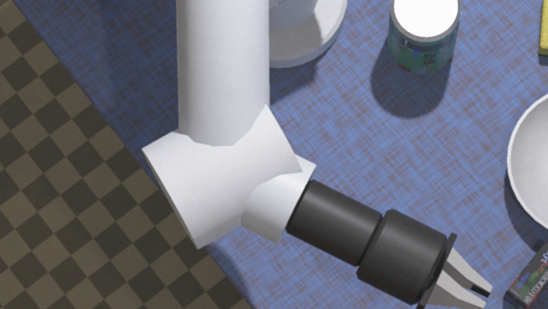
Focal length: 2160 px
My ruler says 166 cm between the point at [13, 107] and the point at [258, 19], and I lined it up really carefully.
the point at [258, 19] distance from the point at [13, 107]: 166 cm
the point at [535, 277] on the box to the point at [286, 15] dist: 43 cm
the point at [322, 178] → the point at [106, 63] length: 30 cm
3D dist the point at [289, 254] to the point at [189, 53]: 41 cm
